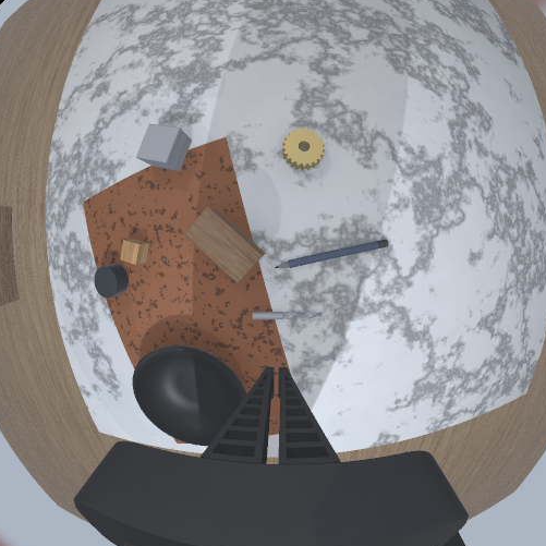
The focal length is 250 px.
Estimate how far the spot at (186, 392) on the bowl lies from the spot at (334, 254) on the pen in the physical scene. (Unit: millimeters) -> The distance from the spot at (334, 254) on the pen to the spot at (186, 392) on the bowl is 287 millimeters.
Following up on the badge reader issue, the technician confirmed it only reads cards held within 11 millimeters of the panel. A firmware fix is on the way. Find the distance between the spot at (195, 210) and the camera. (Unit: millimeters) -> Relative to the camera, the spot at (195, 210) sits at a depth of 289 millimeters.
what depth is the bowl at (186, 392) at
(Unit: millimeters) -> Relative to the camera, the bowl at (186, 392) sits at a depth of 323 millimeters.
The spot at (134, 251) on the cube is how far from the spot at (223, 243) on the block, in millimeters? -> Straight-line distance, the spot at (223, 243) on the block to the spot at (134, 251) on the cube: 124 millimeters.
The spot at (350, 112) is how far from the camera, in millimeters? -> The camera is separated from the spot at (350, 112) by 265 millimeters.
